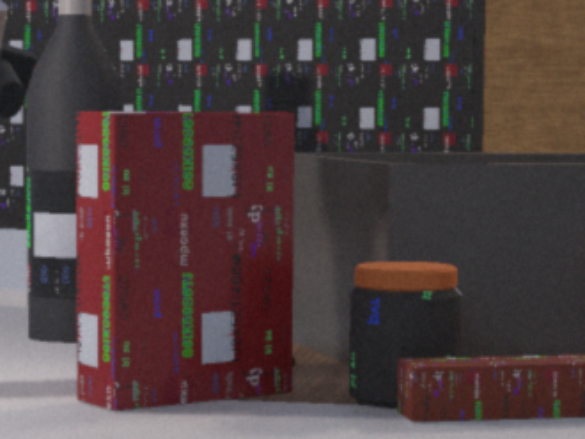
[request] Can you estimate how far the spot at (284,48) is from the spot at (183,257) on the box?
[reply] 0.59m.
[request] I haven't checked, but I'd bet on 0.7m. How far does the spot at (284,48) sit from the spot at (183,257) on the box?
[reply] 0.59m.
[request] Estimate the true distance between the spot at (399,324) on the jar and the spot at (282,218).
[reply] 0.13m.
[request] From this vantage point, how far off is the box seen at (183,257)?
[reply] 1.3m.
